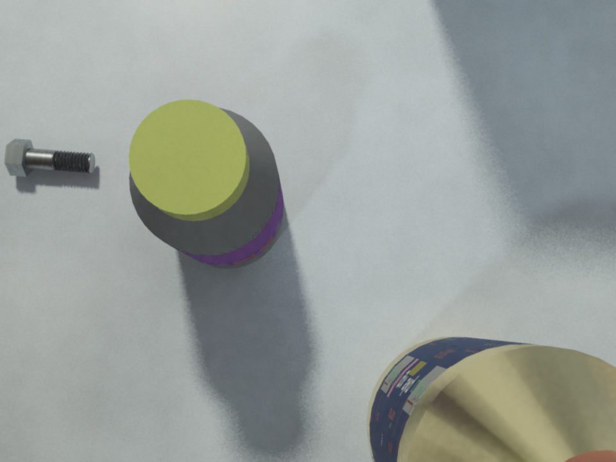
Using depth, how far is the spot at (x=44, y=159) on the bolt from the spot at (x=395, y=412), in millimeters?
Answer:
164 millimetres.
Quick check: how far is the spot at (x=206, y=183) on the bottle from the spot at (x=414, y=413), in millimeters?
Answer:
77 millimetres.
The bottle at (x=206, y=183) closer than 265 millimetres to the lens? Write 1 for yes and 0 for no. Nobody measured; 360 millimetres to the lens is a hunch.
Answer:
1
